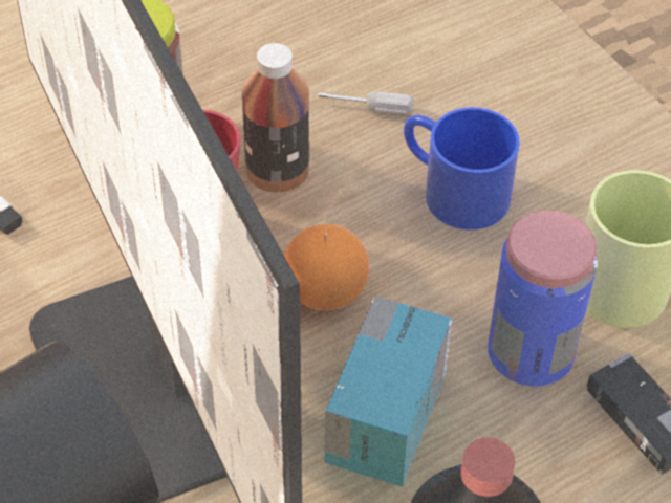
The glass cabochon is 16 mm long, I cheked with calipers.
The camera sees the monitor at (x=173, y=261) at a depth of 997 mm.
